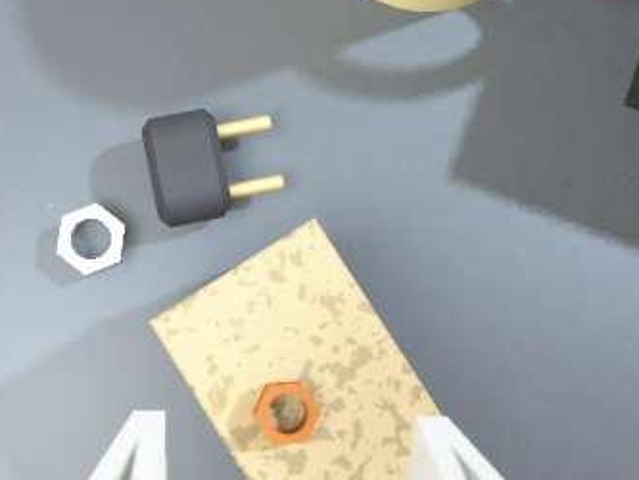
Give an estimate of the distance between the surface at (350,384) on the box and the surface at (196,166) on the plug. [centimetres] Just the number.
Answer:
8
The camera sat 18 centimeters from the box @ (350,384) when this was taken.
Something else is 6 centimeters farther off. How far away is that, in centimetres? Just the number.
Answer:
24
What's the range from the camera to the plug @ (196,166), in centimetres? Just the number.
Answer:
22
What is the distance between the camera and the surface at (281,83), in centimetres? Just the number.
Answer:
26
